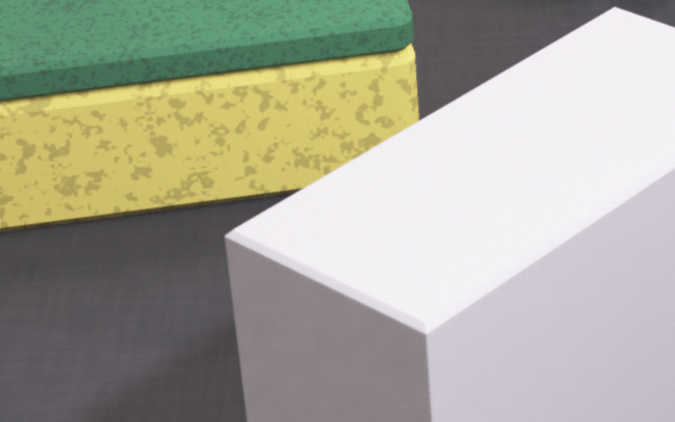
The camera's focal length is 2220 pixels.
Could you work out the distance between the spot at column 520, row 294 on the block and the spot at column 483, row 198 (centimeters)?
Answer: 1.7 centimetres or so.
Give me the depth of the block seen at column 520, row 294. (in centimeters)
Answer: Roughly 26.9 centimetres from the viewpoint.
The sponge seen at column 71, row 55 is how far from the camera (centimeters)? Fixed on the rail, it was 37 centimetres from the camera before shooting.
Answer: That's 37 centimetres.
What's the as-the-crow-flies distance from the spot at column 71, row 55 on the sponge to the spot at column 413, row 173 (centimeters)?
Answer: It comes to 9 centimetres.
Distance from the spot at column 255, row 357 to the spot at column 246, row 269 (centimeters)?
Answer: Straight line: 1.4 centimetres.
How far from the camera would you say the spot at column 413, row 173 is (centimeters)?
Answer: The depth is 30.2 centimetres.
